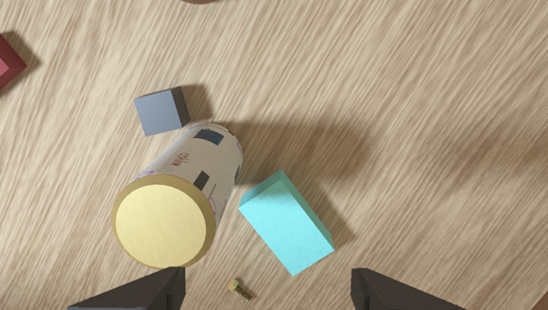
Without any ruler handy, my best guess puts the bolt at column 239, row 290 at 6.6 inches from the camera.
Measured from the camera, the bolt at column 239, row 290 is 14.3 inches away.
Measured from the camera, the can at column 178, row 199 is 8.1 inches away.
